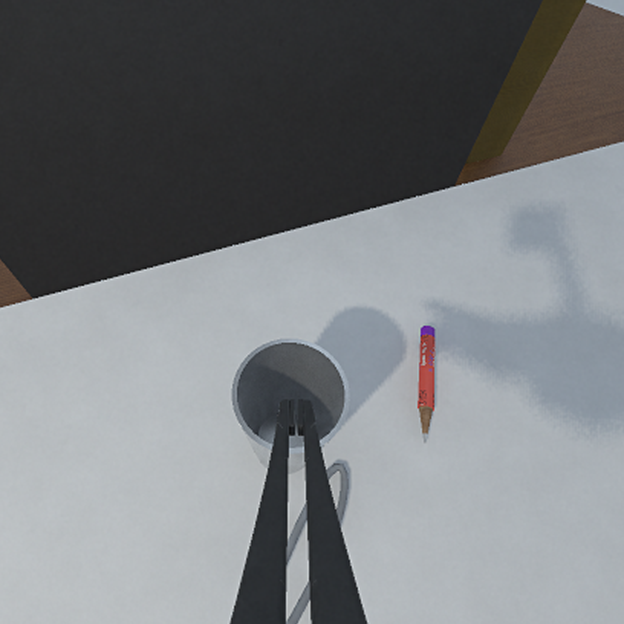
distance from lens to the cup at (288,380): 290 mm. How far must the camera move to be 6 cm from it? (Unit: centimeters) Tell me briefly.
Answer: It works out to 23 cm.
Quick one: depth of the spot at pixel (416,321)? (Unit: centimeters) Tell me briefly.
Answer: Depth: 40.2 cm.
